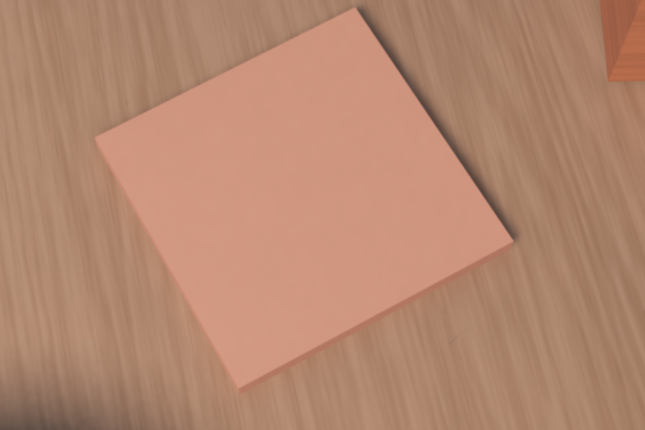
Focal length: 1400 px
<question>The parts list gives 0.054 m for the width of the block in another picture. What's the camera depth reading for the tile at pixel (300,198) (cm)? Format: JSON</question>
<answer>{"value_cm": 38.2}</answer>
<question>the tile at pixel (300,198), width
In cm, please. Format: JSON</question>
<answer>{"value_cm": 8.4}</answer>
